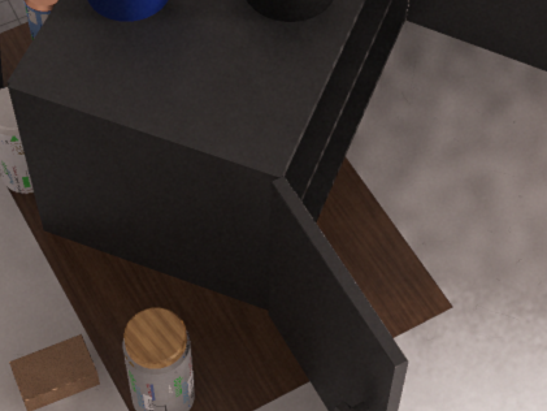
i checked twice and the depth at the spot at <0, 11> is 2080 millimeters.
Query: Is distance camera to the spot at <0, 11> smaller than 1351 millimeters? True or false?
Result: False
